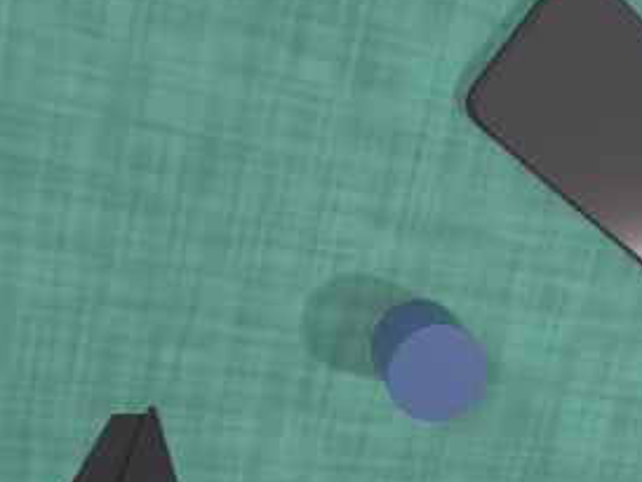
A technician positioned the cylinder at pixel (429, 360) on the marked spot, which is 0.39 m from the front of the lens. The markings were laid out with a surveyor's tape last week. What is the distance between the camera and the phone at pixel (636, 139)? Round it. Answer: Depth: 0.41 m.
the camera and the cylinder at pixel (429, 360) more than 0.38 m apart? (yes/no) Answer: Yes
